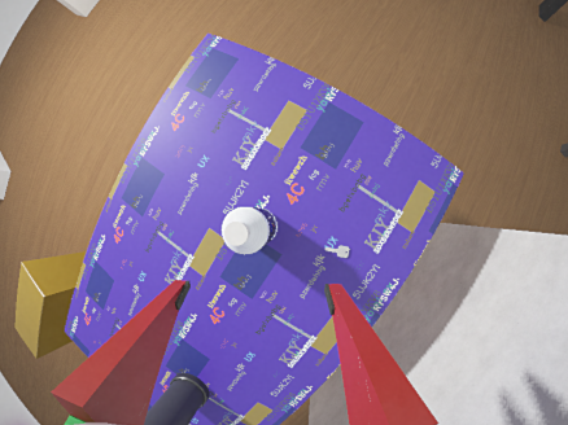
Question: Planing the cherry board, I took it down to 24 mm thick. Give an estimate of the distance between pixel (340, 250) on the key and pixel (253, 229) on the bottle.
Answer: Around 170 mm.

